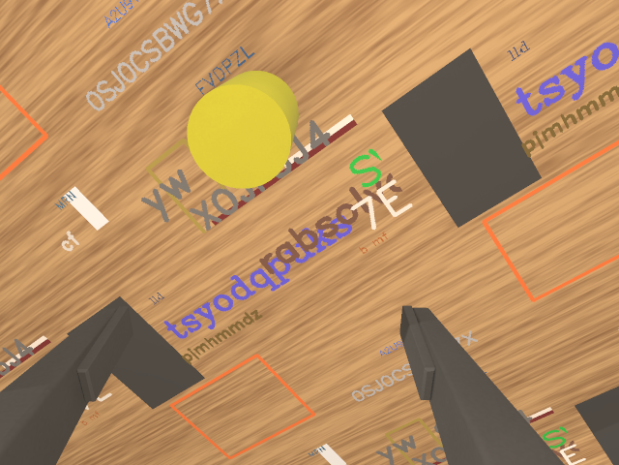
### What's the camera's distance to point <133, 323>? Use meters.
around 0.26 meters

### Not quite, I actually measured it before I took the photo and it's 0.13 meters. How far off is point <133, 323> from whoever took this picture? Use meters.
0.13 meters

